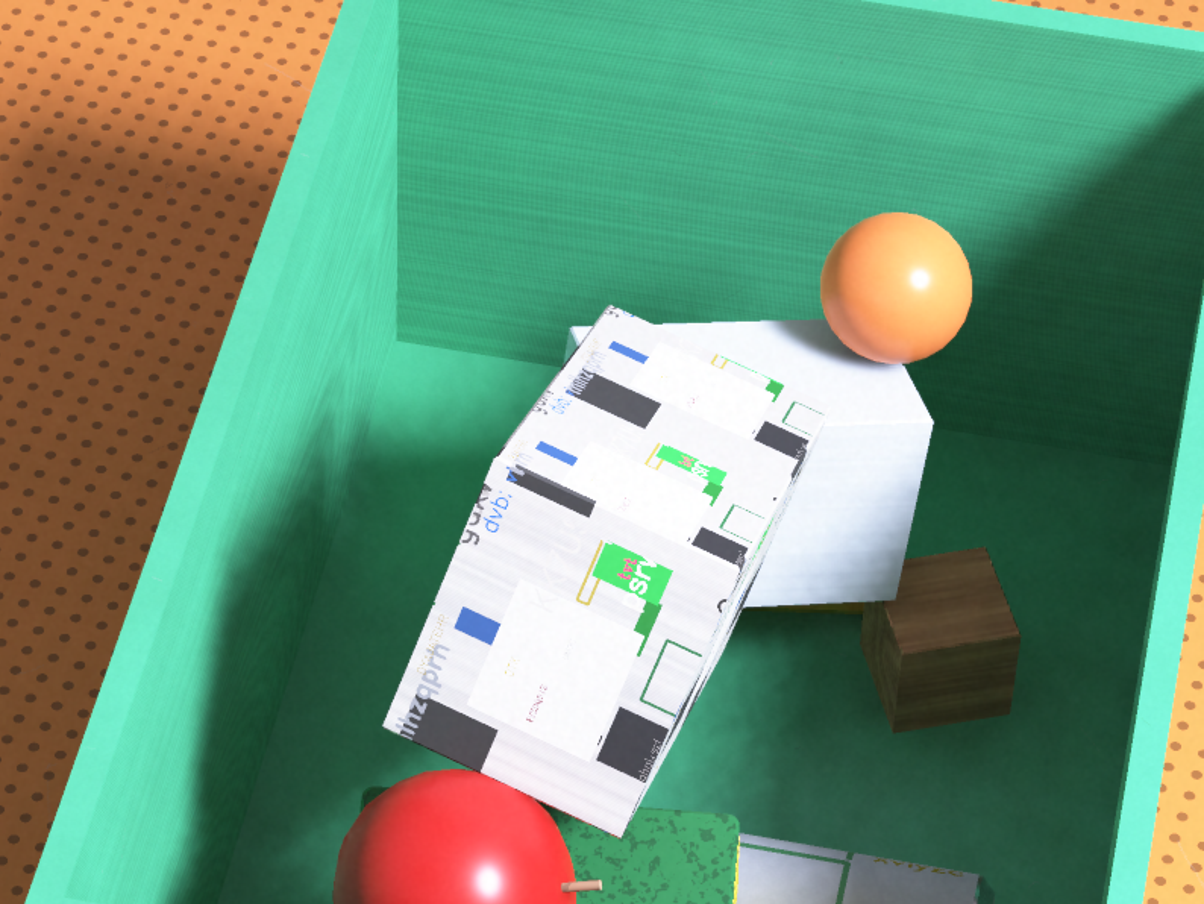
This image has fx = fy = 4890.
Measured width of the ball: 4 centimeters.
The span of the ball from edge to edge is 4 centimeters.
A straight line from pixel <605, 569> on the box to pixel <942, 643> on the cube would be 21 centimeters long.
